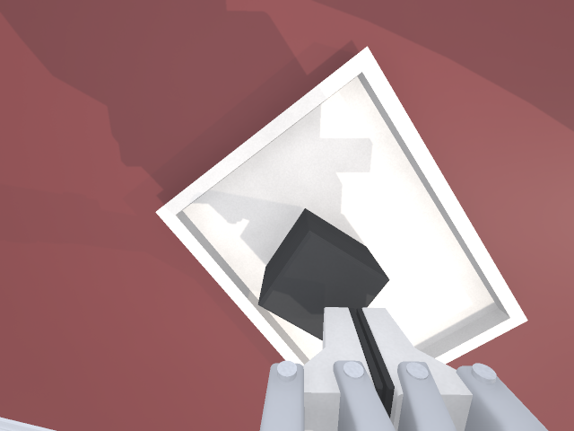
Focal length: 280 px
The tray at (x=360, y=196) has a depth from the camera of 5 inches.
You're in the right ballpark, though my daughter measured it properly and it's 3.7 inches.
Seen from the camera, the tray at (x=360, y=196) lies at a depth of 3.7 inches.
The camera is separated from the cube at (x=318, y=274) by 2.9 inches.
